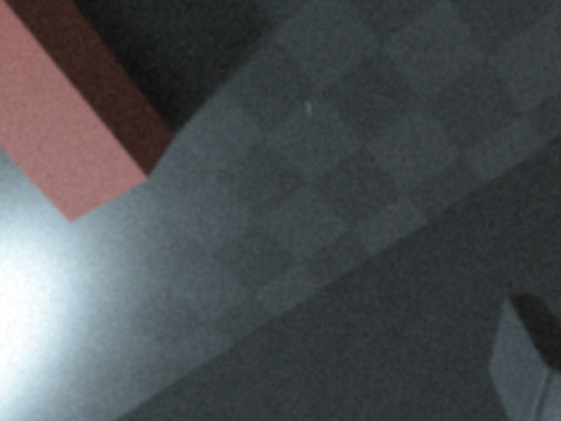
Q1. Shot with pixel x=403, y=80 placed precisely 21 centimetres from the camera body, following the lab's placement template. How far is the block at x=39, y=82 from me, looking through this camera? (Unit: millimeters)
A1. 178 mm

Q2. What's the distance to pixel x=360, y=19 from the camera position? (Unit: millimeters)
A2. 199 mm

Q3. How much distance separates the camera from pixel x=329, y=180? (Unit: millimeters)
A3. 235 mm

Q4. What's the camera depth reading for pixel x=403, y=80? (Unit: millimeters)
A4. 210 mm

